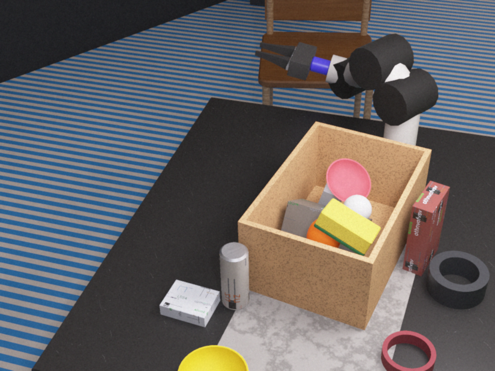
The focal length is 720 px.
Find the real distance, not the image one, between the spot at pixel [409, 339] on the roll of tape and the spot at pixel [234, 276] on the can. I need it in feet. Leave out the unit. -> 1.1
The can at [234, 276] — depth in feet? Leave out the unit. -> 4.3
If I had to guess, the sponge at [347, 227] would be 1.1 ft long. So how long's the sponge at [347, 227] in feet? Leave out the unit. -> 0.3
